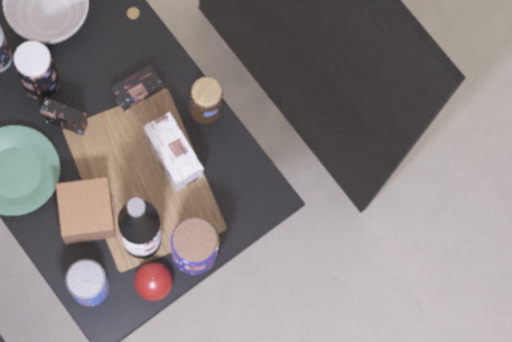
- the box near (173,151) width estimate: 0.07 m
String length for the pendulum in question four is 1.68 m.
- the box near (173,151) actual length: 0.14 m
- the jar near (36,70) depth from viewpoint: 2.06 m
